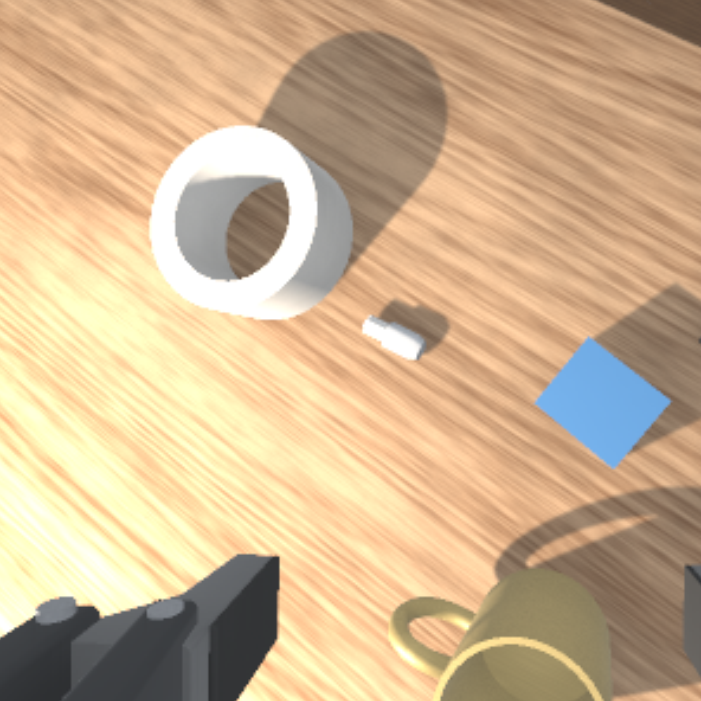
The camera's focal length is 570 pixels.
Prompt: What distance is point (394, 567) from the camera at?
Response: Approx. 34.9 cm.

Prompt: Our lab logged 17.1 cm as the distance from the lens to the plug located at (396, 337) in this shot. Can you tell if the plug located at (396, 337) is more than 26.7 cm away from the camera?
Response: No.

